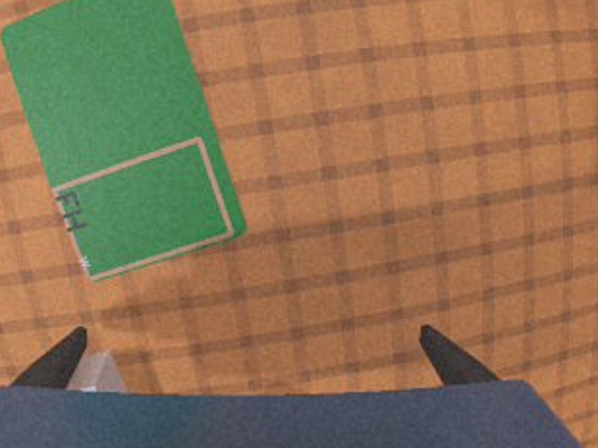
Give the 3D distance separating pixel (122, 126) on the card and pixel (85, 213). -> Approximately 1.2 in.
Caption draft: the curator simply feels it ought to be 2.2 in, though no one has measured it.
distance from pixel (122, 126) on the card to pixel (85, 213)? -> Looks like 1.2 in.
